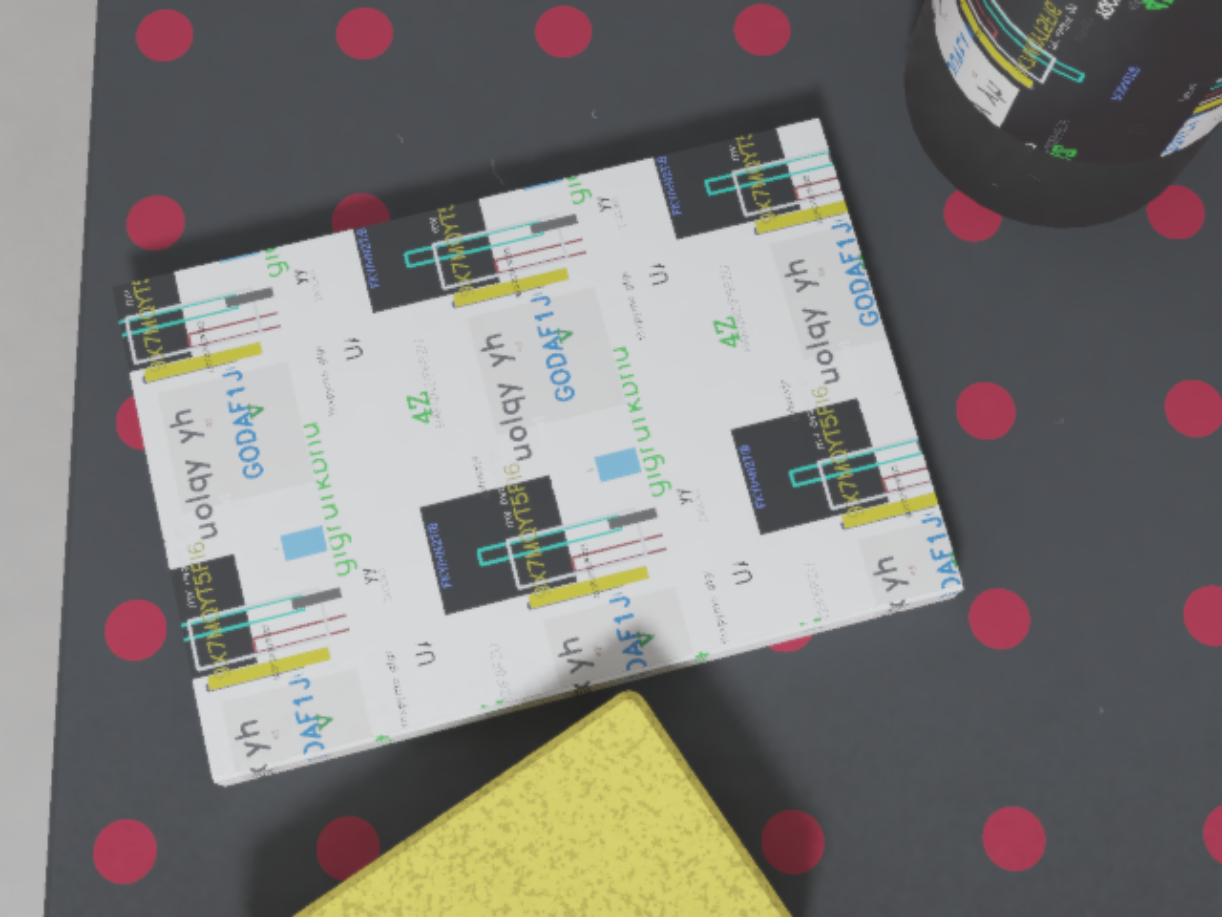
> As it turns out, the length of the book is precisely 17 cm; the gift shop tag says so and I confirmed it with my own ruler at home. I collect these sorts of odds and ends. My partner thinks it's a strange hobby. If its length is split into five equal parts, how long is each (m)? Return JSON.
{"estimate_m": 0.034}
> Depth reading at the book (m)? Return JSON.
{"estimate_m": 0.41}
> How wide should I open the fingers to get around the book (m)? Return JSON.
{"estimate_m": 0.118}
